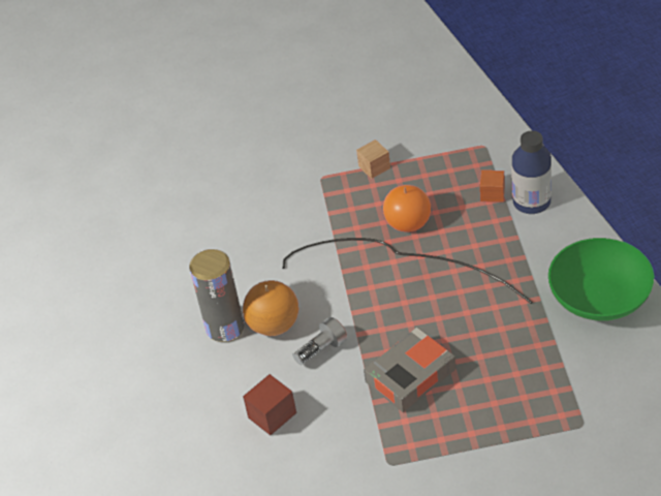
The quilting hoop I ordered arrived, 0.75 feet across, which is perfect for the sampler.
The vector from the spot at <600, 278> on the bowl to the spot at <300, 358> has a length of 1.4 feet.
